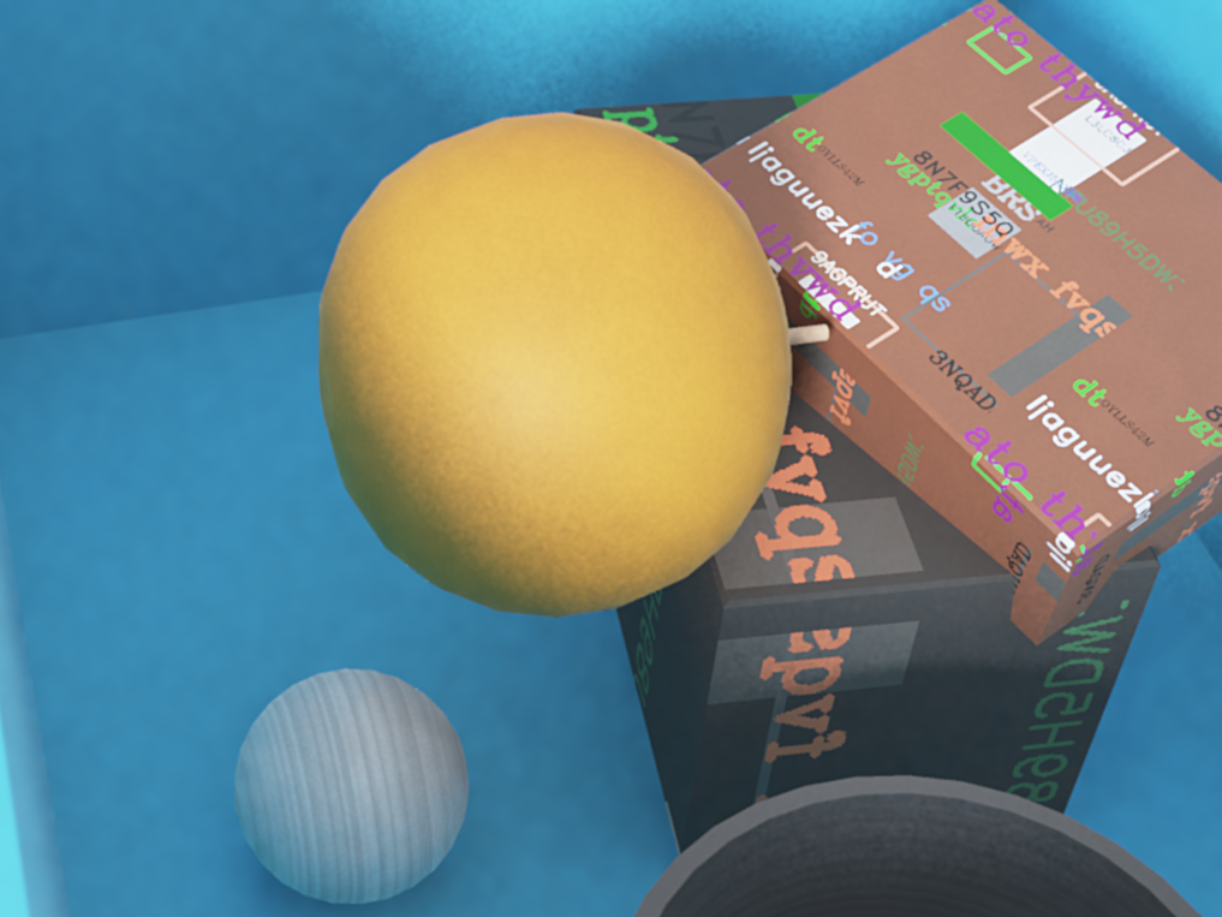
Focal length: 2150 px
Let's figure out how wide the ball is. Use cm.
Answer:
3.9cm
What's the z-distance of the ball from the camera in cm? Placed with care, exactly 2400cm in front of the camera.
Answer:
I think there's been a mix-up: it looks like 34.7cm, not 2400cm.
